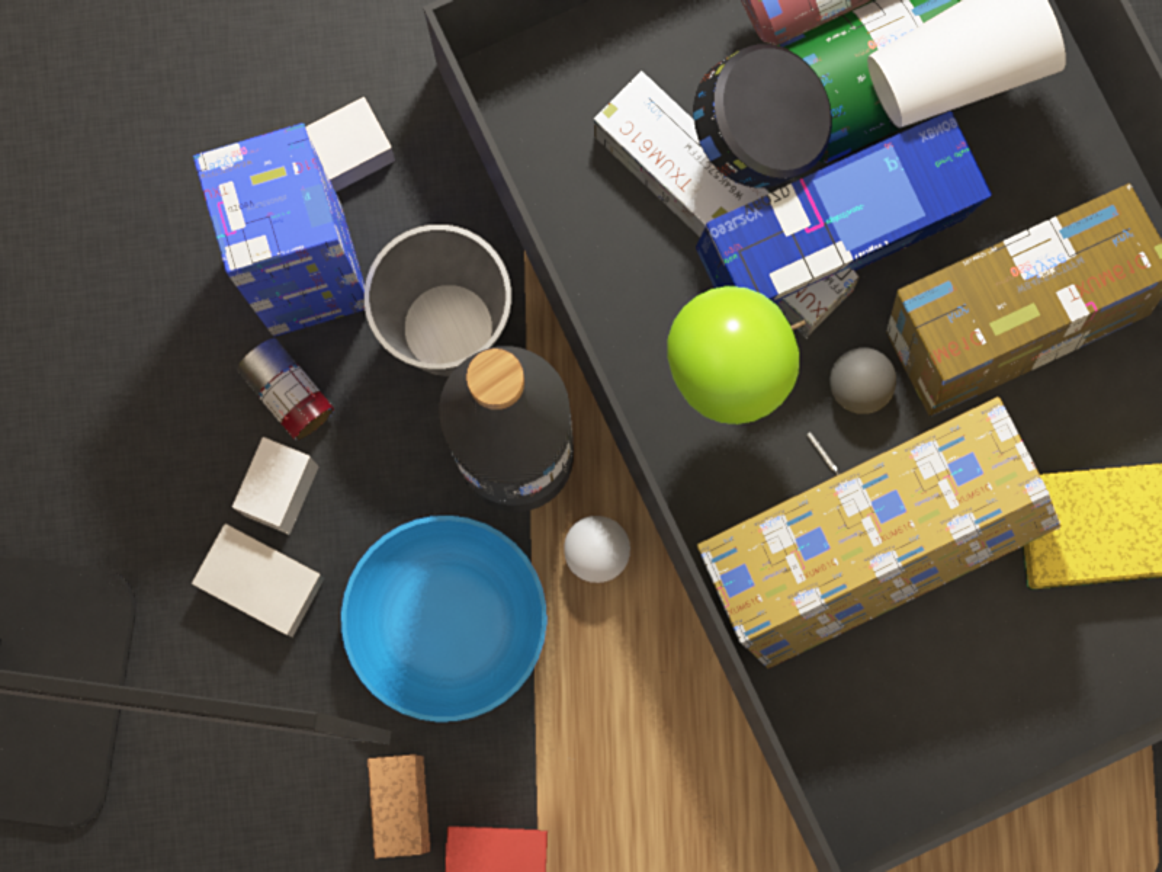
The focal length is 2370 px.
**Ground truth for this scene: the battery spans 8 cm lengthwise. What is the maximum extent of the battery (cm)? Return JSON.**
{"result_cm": 8}

